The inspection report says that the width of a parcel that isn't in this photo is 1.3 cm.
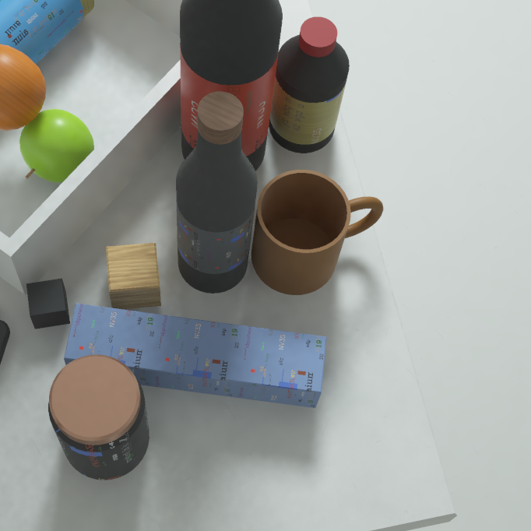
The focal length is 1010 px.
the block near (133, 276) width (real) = 4 cm.
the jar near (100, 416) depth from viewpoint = 68.6 cm.
